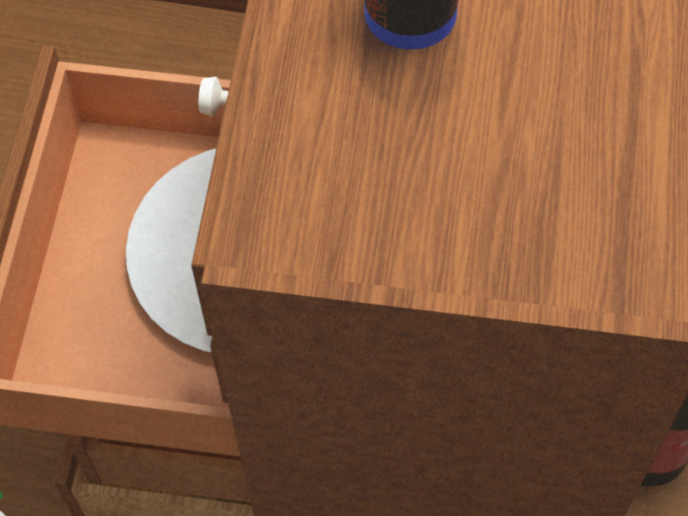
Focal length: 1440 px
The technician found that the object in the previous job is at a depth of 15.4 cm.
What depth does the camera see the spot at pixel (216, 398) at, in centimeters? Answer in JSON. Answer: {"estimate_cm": 121.2}
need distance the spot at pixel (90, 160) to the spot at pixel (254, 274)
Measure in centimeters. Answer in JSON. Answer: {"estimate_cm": 50.5}
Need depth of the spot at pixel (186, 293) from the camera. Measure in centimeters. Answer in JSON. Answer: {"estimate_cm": 125.1}
